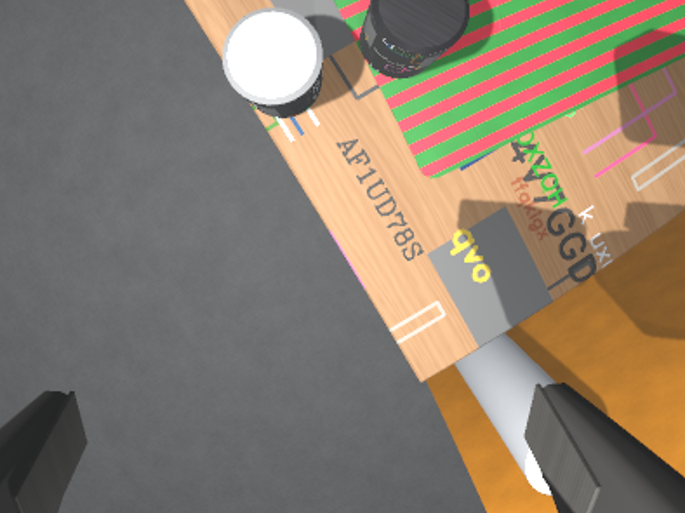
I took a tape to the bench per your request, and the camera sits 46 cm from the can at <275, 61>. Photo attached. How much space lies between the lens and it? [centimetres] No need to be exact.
46 cm
